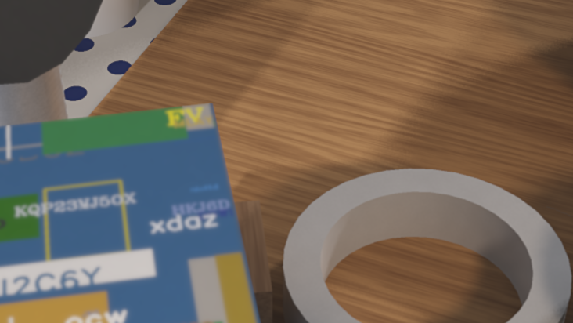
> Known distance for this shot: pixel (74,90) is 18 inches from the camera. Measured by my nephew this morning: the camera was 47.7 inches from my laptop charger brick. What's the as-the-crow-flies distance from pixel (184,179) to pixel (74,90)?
Approx. 10.3 inches.
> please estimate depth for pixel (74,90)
18 inches.
